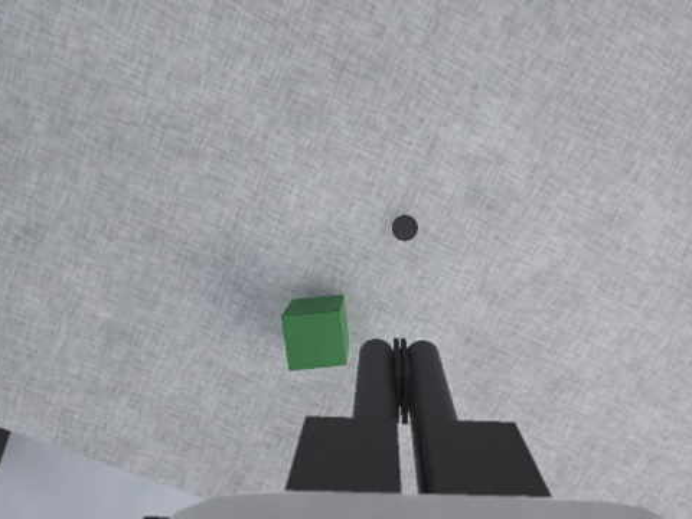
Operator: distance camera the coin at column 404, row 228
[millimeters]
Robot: The camera is 258 millimeters from the coin at column 404, row 228.
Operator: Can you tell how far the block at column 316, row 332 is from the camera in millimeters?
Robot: 237 millimeters from the camera.
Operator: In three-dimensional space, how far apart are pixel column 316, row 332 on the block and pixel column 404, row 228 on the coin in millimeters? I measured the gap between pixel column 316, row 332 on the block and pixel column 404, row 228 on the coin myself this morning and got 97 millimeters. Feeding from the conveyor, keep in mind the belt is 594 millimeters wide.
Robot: It's 97 millimeters.
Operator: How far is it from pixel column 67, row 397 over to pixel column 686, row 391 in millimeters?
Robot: 501 millimeters
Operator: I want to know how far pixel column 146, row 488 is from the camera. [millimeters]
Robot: The depth is 1391 millimeters.
